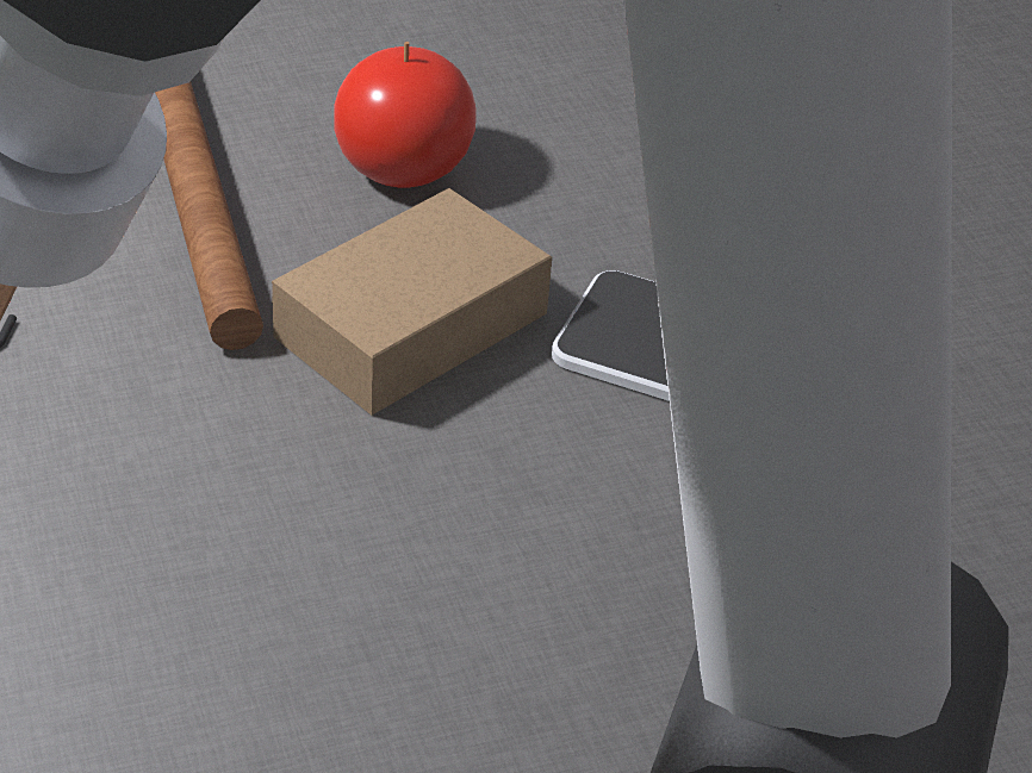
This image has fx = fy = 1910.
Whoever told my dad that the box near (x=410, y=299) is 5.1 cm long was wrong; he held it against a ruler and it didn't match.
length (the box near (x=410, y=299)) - 11.6 cm
